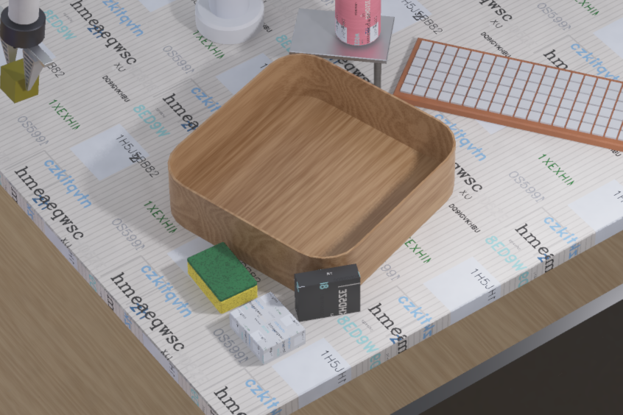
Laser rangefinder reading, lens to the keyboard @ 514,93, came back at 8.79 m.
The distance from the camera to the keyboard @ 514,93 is 8.79 m.
